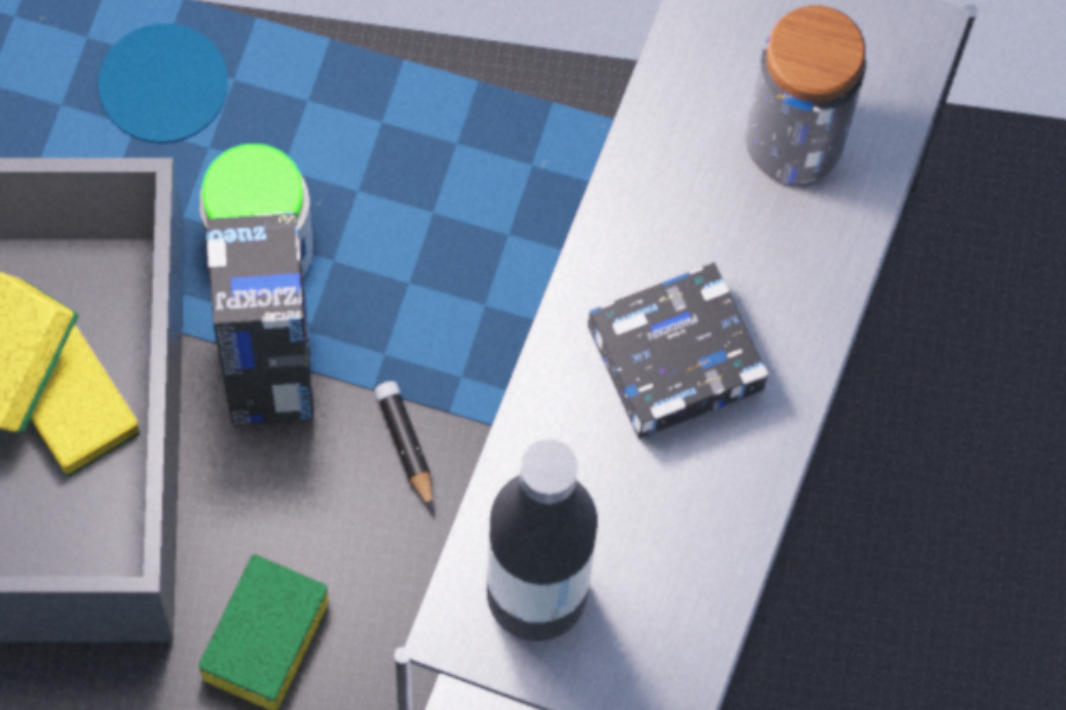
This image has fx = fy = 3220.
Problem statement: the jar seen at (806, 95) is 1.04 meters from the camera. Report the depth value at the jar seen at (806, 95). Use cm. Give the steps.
Depth = 104.0 cm (your figure)
There's nothing to calculate: the depth is 104.0 cm.
